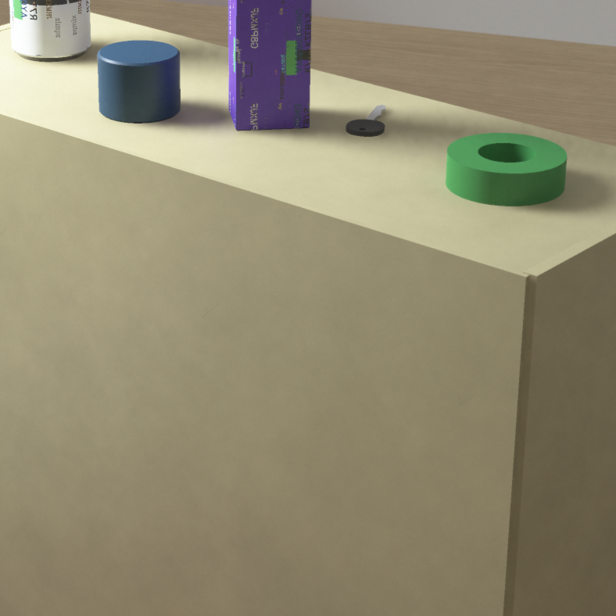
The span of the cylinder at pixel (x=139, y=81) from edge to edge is 0.049 meters.
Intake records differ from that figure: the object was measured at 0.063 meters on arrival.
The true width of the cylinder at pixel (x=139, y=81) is 0.063 meters.
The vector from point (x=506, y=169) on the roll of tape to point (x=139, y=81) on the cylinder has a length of 0.309 meters.
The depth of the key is 1.528 meters.
